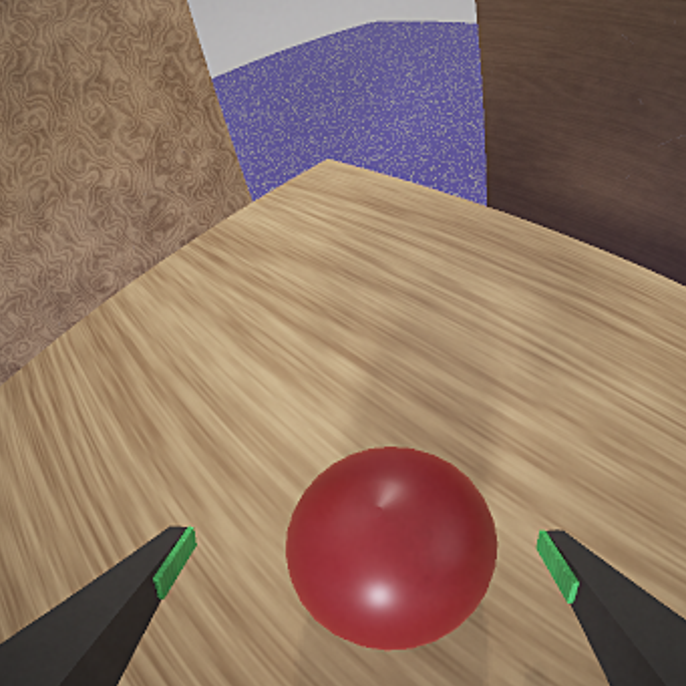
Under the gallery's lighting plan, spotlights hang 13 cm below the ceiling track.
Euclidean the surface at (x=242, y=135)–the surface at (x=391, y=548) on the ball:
268.5 cm.
